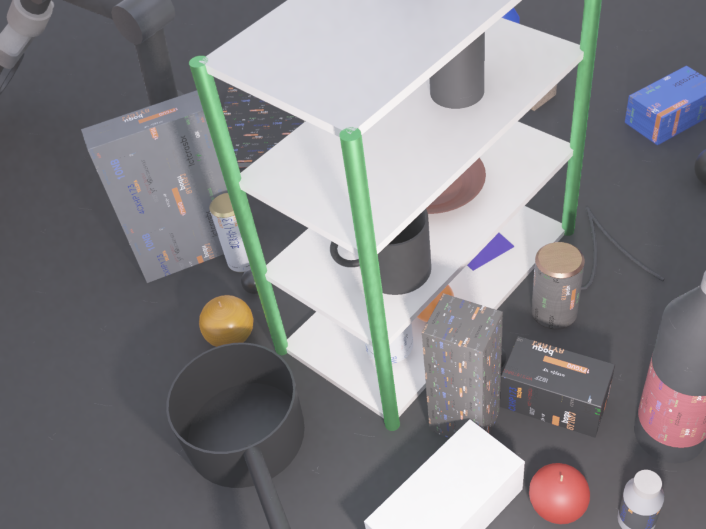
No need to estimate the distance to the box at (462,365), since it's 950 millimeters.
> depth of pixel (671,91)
Around 1398 millimeters
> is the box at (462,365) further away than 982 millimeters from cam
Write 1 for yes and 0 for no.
0
